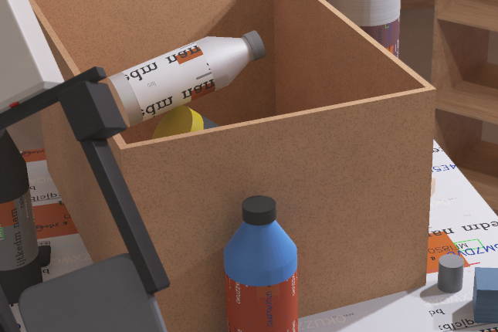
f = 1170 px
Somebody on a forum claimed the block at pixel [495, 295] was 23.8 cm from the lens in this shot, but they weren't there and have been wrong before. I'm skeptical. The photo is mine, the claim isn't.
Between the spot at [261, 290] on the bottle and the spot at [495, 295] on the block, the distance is 23.9 cm.
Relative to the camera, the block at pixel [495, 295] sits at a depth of 111.7 cm.
